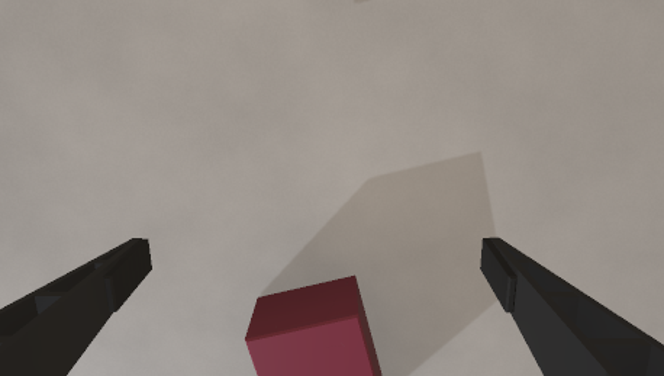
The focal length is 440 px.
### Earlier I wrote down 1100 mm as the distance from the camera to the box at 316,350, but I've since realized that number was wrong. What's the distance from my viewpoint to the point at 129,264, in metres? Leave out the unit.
0.128

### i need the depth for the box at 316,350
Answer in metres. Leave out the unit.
0.169

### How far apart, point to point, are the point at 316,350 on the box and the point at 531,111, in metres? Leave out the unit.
0.123

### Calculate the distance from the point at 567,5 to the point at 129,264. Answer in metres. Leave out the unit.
0.172

